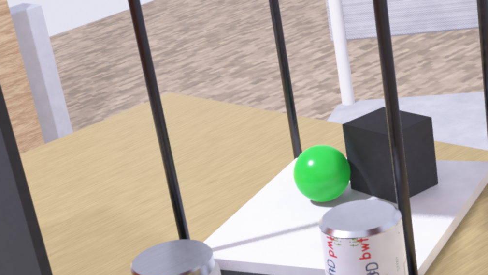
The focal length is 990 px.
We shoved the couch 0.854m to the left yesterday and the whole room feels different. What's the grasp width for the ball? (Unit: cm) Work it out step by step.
Depth ≈ 114.5 cm
Edge pixels: (293, 173), (350, 173)
Size in the image = 350 − 293 = 57 px
Actual size = depth × size in the image / focal length = 114.5 × 57 / 990 = 6.6 cm
